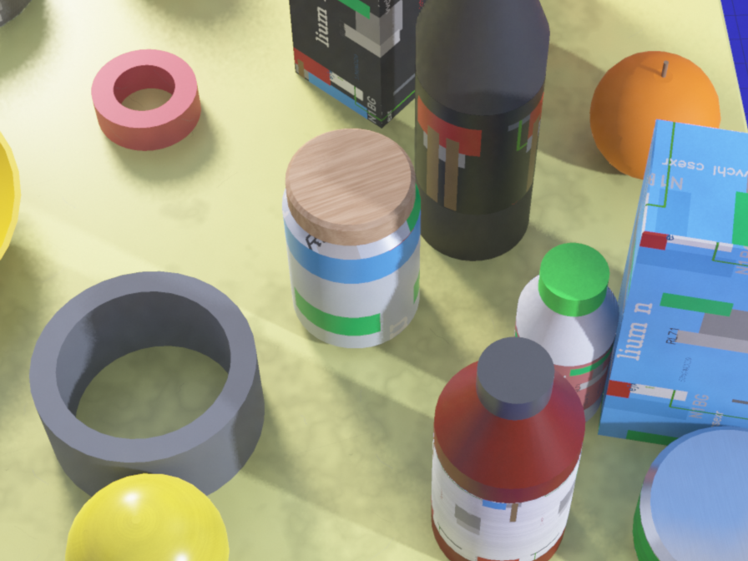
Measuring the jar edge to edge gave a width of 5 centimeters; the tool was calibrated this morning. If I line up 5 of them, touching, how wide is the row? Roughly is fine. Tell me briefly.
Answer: That comes to 25 centimeters.
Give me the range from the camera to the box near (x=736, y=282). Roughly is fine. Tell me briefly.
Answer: That's 50 centimeters.
